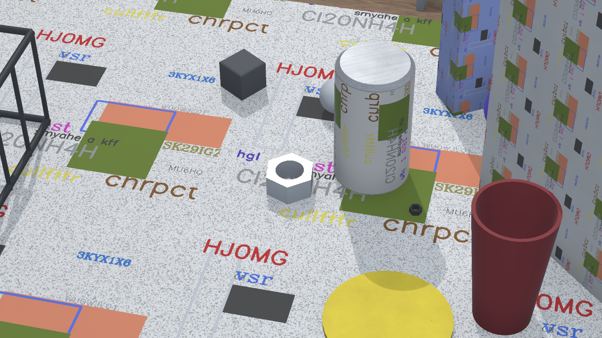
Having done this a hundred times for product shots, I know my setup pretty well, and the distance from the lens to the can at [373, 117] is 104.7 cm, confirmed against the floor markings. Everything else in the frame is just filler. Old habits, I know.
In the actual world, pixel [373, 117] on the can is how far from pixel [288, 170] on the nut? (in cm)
about 11.2 cm
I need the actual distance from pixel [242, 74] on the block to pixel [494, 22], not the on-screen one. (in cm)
about 23.5 cm
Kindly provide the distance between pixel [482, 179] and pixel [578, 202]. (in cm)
about 12.5 cm
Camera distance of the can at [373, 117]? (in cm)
104.7 cm
